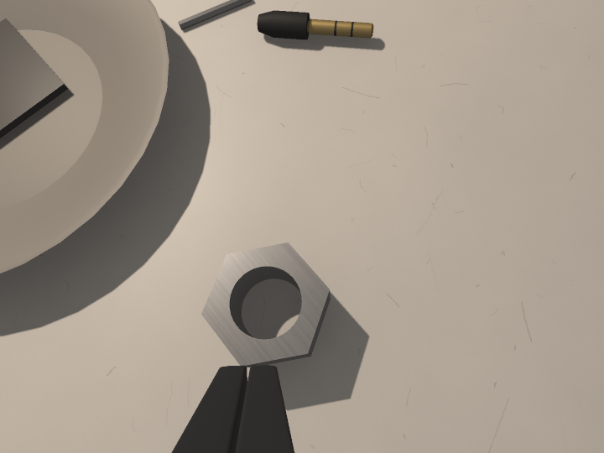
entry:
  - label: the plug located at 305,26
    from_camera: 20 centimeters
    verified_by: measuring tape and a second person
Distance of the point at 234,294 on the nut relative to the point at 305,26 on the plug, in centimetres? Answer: 12.4 centimeters.
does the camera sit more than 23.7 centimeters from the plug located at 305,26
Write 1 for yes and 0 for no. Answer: 0
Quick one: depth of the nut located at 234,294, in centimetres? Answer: 15.7 centimeters.
